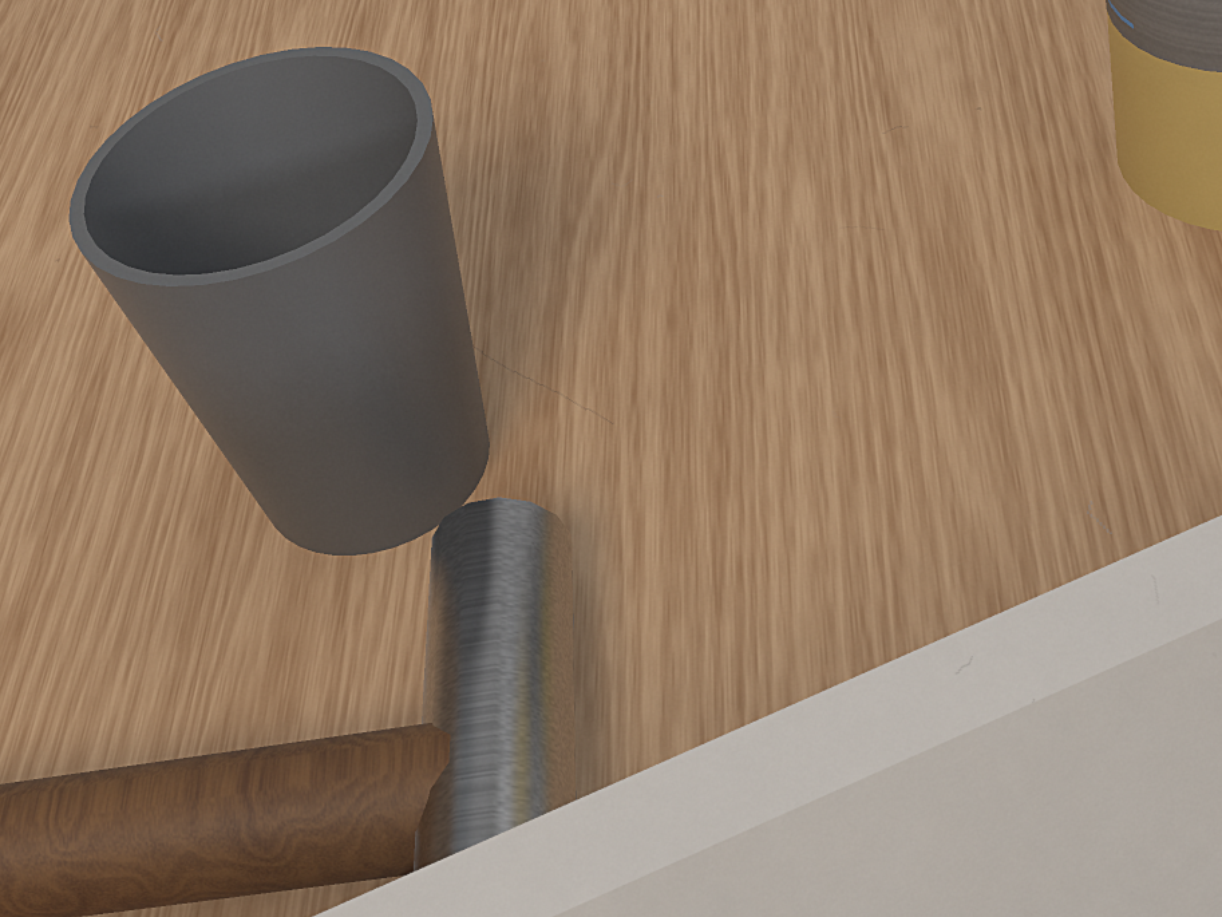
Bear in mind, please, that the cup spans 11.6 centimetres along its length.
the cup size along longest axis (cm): 11.6
